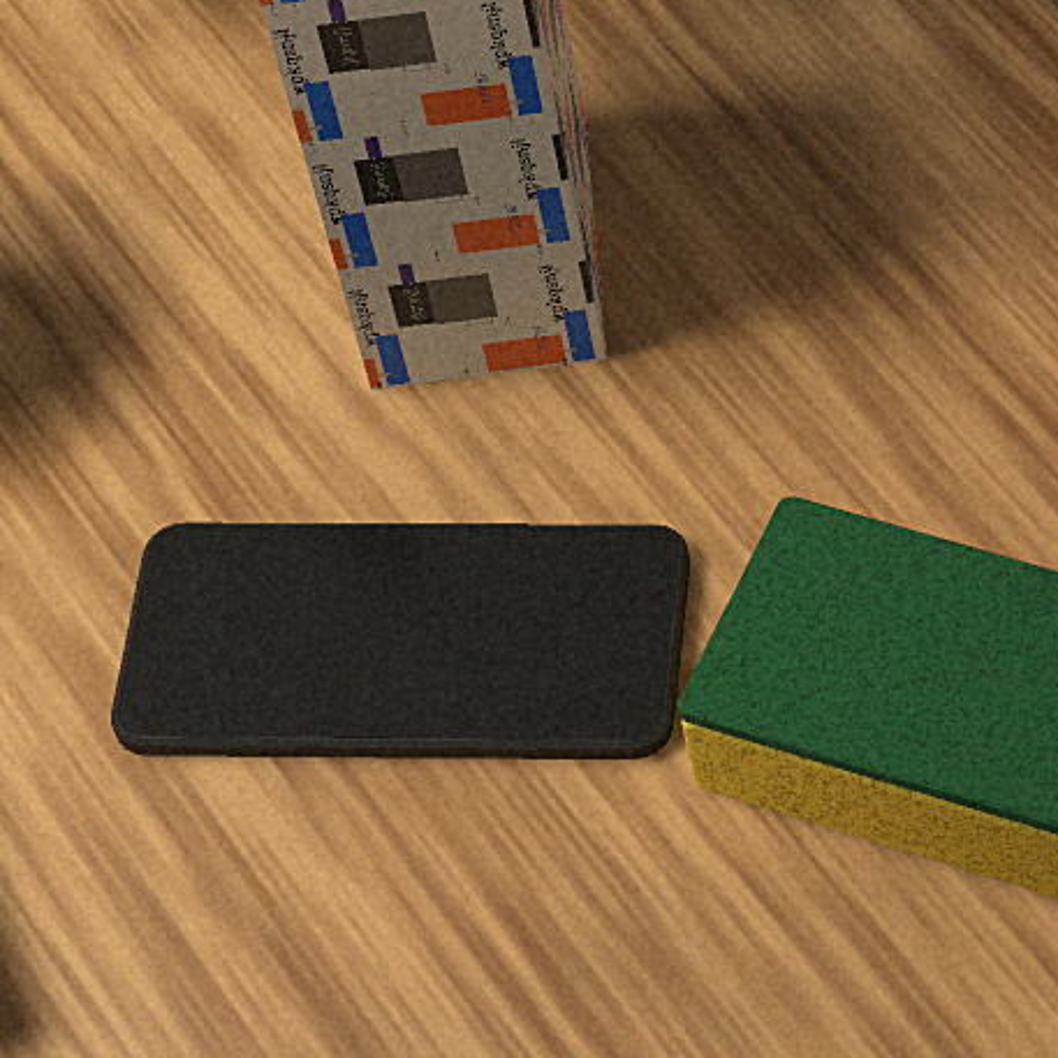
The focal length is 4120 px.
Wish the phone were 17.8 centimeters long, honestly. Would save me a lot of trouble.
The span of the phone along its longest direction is 15.2 centimeters.
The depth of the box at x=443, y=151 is 110 centimeters.
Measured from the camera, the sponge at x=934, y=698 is 105.9 centimeters away.
